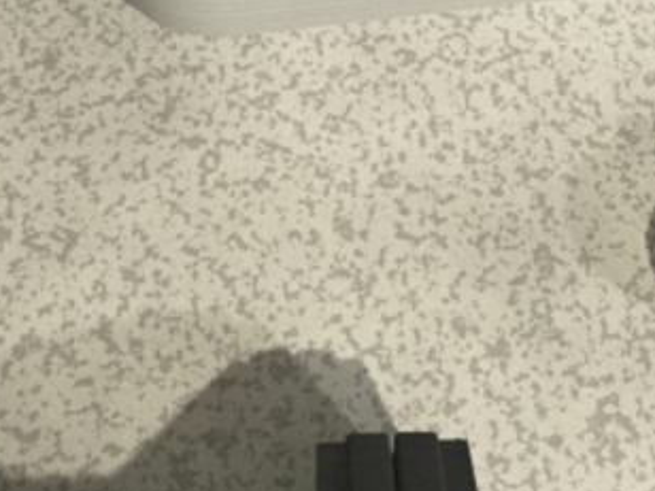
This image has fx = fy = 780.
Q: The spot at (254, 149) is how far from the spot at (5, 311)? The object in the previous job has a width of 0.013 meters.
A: 0.056 meters
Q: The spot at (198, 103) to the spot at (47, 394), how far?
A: 0.063 meters
